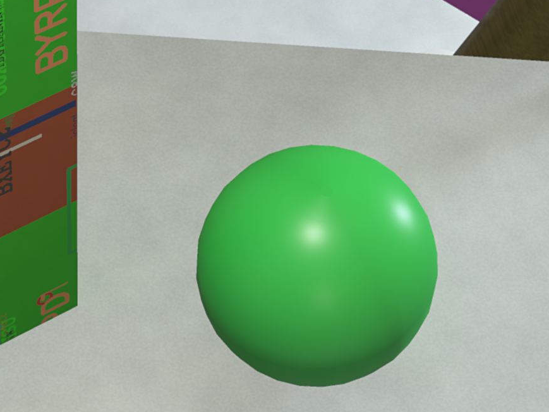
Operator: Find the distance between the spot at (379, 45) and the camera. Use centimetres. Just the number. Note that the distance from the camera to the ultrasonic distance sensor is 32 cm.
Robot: 124.6
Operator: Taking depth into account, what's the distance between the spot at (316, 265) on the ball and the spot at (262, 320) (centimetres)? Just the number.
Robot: 2.3
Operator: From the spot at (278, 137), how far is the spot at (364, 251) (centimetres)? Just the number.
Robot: 11.8
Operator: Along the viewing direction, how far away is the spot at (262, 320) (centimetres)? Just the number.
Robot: 68.6
